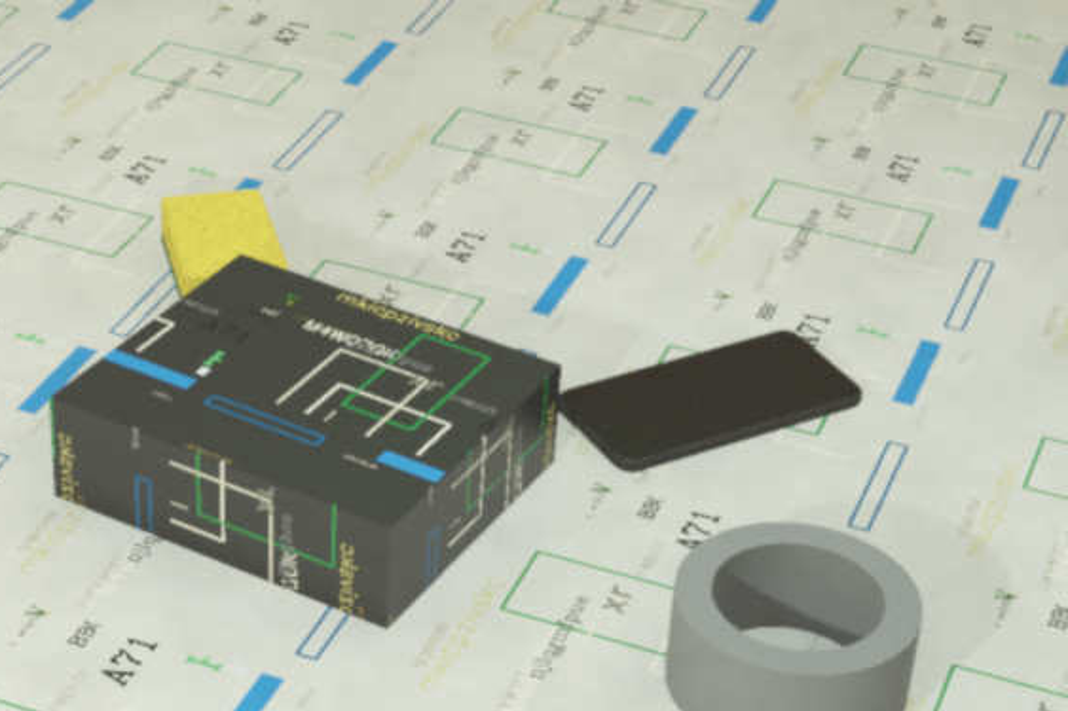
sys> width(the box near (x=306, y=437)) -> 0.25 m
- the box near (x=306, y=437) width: 0.25 m
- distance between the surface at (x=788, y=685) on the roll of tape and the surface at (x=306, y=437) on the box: 0.315 m
